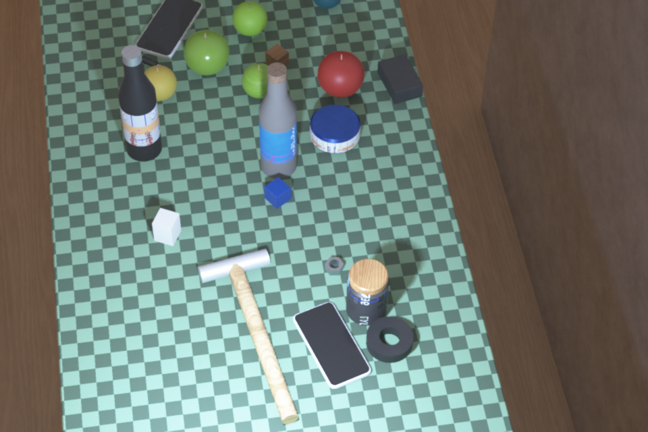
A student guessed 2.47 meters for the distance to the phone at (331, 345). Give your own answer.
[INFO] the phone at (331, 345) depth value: 2.18 meters
